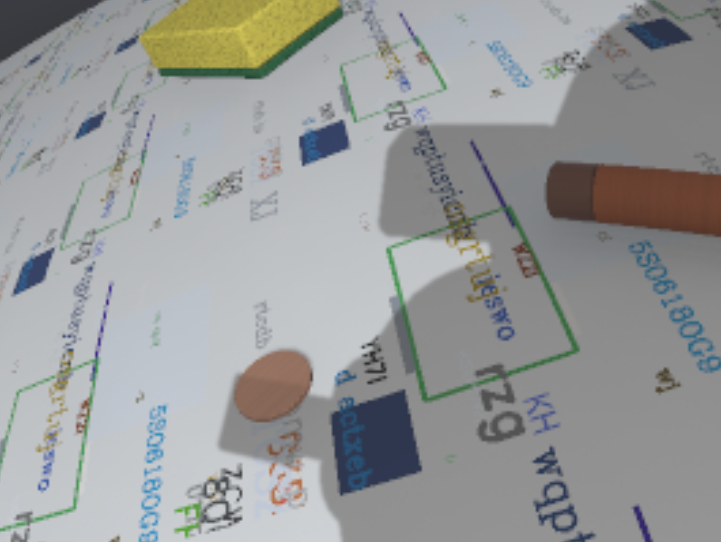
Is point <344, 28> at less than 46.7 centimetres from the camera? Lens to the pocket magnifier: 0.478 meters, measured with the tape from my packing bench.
yes
